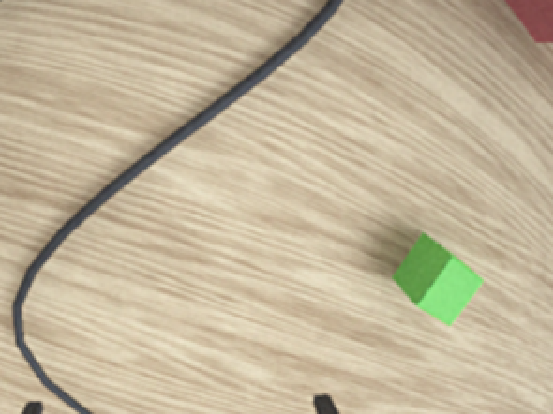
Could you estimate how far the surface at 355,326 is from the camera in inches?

About 8.3 inches

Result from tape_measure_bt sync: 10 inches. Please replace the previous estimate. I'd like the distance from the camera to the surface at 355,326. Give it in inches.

10 inches

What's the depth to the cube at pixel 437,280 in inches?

About 8.3 inches

